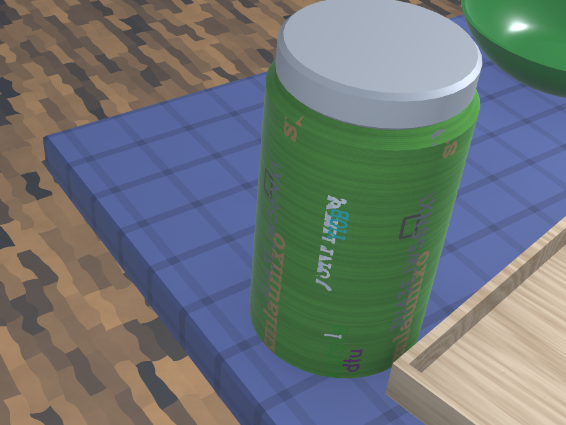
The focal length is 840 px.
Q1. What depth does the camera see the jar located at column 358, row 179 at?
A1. 11.8 in.

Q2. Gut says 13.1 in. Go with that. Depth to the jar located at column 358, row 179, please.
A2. 11.8 in.

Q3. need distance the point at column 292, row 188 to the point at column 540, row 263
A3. 7.1 in.

